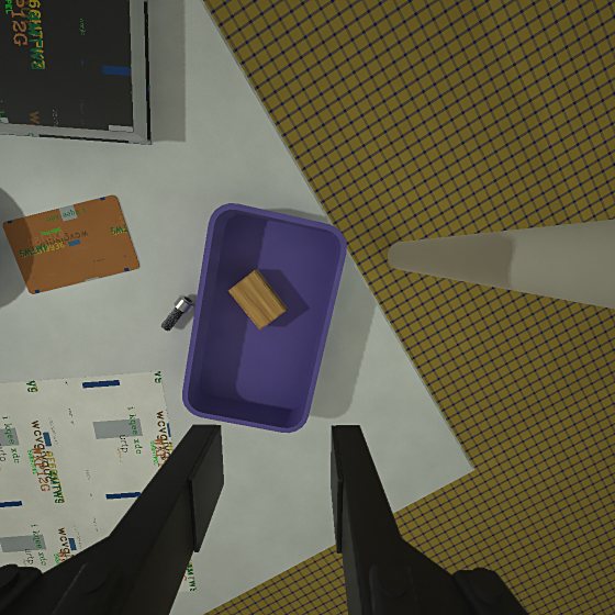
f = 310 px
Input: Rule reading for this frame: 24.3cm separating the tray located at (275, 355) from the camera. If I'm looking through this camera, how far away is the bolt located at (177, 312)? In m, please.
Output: The depth is 0.229 m.
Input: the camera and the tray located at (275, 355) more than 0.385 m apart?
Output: No.
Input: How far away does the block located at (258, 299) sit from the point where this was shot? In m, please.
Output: The depth is 0.219 m.
